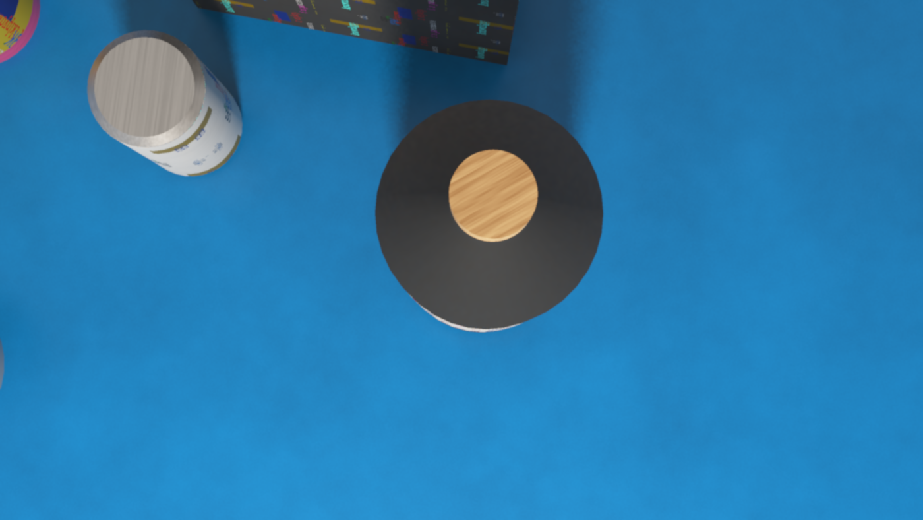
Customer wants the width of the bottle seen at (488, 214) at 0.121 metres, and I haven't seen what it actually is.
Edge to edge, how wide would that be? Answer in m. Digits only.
0.087

